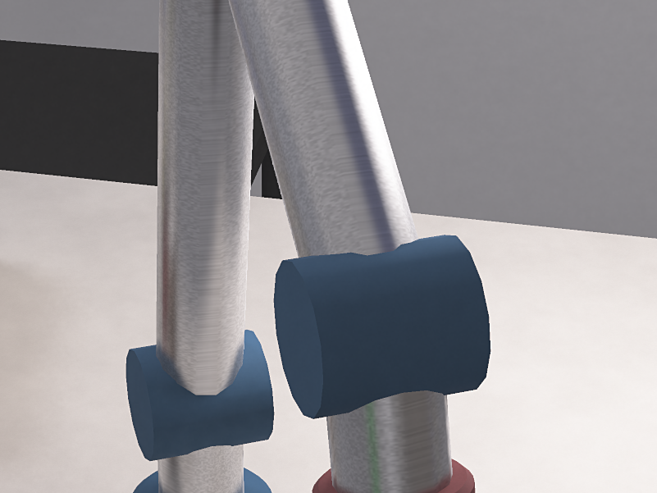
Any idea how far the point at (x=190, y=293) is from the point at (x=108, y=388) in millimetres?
301 mm.
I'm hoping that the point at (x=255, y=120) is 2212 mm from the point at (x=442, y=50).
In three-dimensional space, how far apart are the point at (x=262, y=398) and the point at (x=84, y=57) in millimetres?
1483 mm.
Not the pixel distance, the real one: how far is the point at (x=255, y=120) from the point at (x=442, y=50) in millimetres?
1354 mm.
